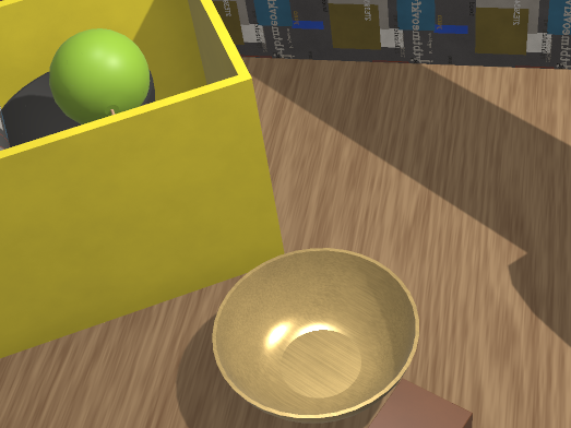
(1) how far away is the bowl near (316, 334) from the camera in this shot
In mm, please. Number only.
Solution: 913
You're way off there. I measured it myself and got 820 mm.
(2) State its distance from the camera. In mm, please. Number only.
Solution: 820
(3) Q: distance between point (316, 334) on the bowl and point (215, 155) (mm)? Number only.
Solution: 162
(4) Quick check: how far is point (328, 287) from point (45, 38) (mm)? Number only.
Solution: 305
